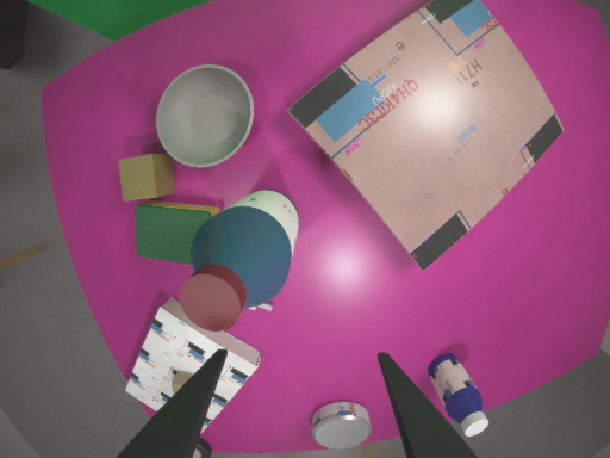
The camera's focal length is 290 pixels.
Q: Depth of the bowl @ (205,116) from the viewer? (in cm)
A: about 28.1 cm
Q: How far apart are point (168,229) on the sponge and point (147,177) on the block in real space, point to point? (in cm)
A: about 5.8 cm
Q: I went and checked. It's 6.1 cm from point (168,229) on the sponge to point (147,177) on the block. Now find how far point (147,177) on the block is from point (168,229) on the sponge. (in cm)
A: 6.1 cm
